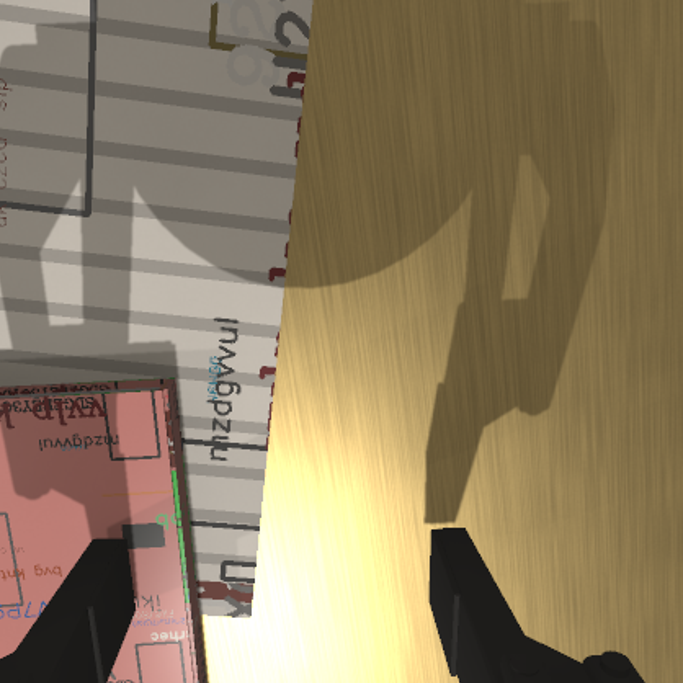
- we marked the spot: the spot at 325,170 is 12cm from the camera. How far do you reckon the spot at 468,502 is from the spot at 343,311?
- 5cm
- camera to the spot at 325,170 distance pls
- 12cm
